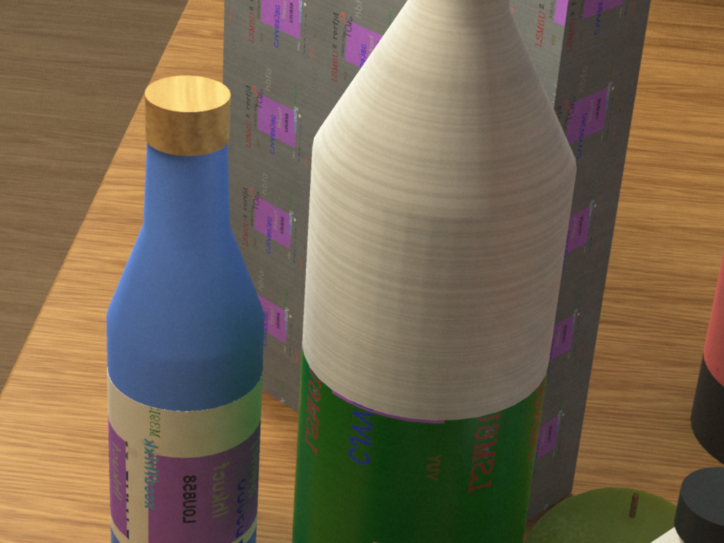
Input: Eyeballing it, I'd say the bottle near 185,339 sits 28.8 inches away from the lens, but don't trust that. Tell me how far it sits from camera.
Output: About 23.8 inches from the camera.
